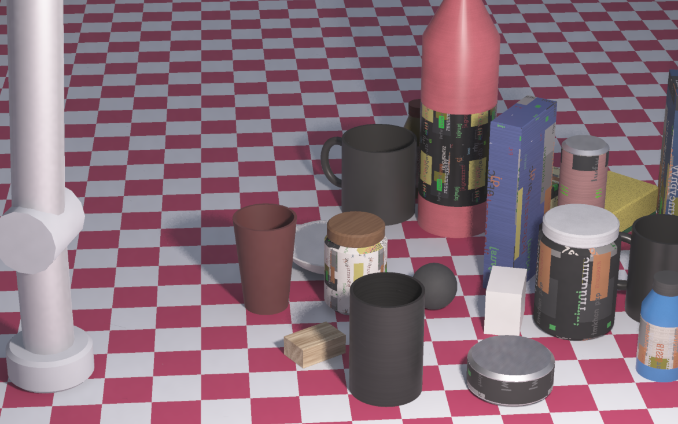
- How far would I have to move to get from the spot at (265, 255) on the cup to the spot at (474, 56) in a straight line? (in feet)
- In the real scene, the spot at (265, 255) on the cup and the spot at (474, 56) are separated by 1.1 ft, point to point.
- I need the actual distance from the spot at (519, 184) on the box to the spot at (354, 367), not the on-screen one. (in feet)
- Measured in 3D, the distance from the spot at (519, 184) on the box to the spot at (354, 367) is 0.9 ft.
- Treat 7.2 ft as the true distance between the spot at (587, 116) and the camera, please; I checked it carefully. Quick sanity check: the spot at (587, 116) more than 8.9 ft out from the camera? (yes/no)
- no
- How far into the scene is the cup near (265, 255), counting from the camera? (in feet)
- Measured from the camera, the cup near (265, 255) is 5.4 ft away.
